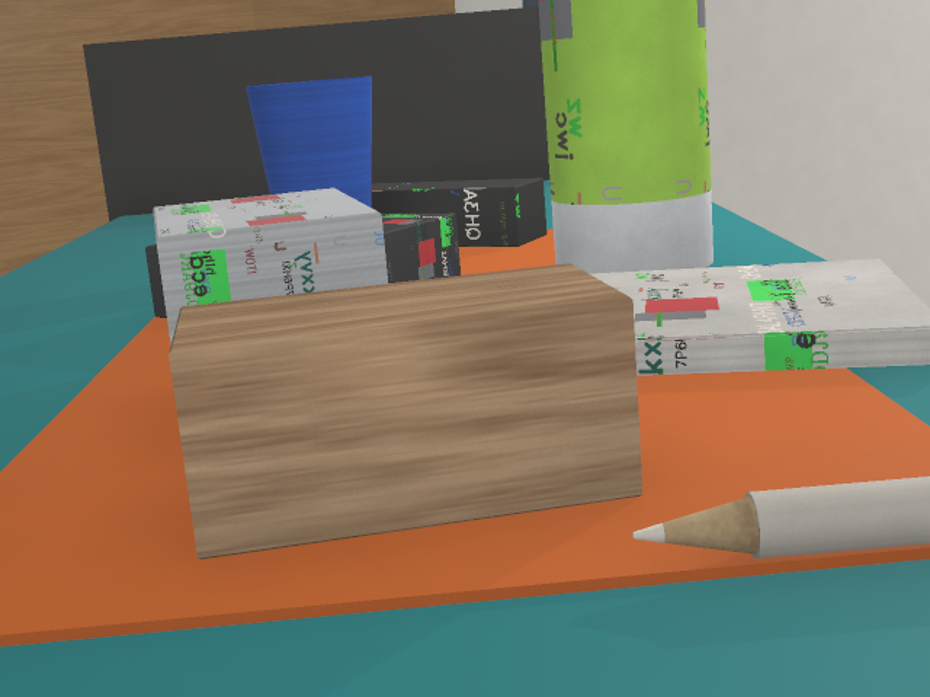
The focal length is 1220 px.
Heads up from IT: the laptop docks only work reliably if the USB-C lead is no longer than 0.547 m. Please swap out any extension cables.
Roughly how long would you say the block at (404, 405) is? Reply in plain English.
I'd put the block at (404, 405) at 0.12 m.

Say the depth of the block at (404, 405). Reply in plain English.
0.317 m, roughly.

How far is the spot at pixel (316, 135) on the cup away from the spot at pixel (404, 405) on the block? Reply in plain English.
The distance is about 0.456 m.

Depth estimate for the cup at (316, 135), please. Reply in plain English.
Around 0.743 m.

